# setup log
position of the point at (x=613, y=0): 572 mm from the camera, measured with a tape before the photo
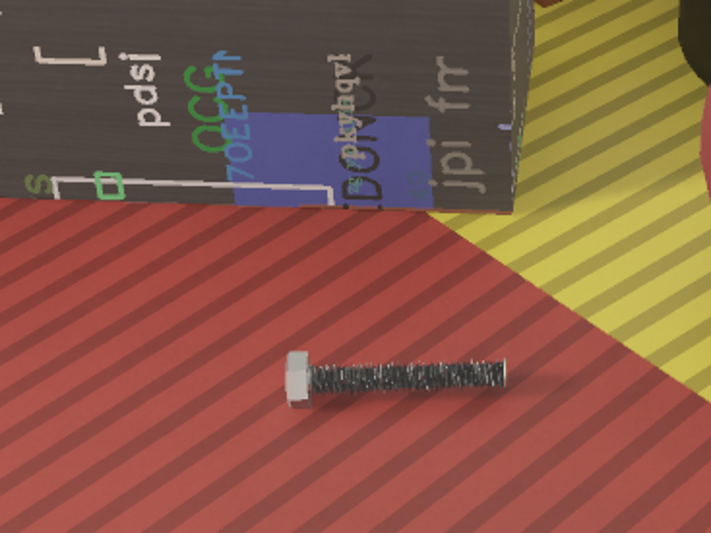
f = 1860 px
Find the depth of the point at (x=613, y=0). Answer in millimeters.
Using the given value, 572 mm.

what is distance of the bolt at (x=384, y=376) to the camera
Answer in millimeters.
426 mm.

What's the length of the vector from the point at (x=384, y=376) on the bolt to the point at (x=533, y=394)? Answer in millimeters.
I get 35 mm.

